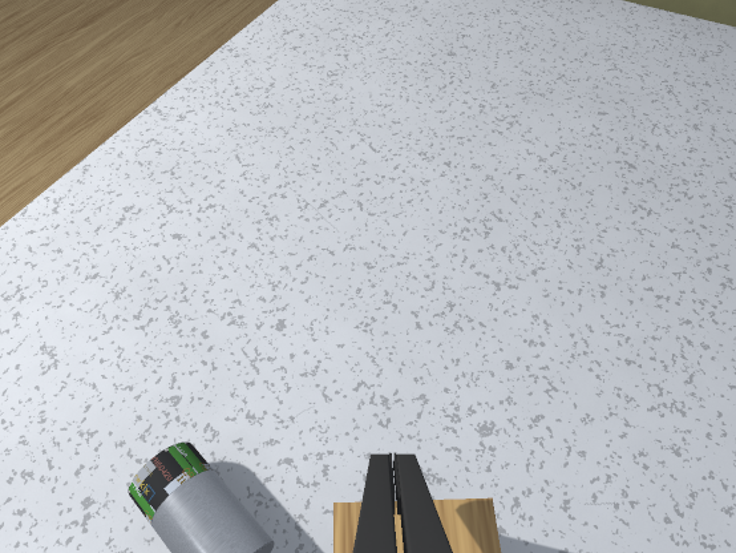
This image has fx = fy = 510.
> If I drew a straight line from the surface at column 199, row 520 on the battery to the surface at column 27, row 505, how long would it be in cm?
9.9 cm
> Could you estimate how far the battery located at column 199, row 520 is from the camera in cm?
21 cm
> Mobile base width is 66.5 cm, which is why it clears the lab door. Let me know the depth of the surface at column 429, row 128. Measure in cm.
40.4 cm
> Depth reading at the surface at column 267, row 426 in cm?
26.7 cm
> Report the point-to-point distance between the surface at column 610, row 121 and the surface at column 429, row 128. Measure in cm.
14.5 cm
